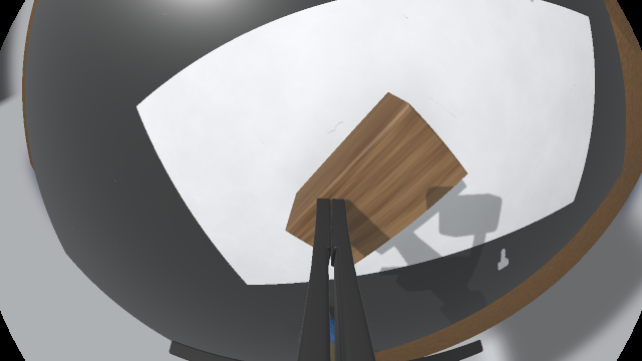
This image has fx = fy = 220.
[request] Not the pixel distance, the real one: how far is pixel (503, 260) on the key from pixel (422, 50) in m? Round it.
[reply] 0.3
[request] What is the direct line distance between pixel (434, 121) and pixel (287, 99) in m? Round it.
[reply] 0.11
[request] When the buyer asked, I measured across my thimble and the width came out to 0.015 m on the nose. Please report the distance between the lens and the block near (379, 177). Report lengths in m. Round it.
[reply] 0.12
